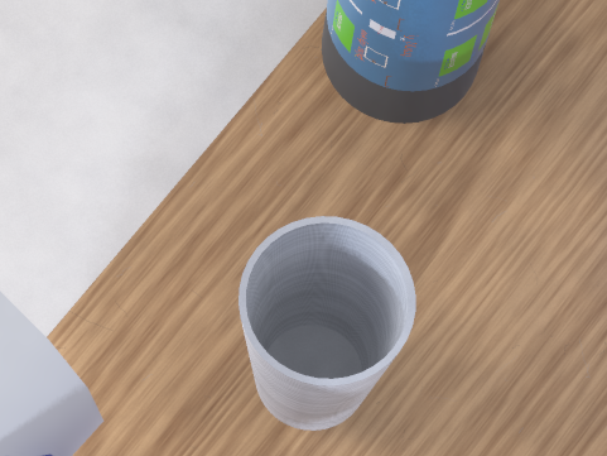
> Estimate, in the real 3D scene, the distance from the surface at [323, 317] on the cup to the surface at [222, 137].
roughly 104 mm
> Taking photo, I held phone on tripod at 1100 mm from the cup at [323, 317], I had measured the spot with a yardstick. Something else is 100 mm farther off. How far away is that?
1200 mm
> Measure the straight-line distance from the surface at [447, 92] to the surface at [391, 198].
roughly 53 mm
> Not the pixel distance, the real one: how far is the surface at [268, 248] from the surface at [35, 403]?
roughly 400 mm
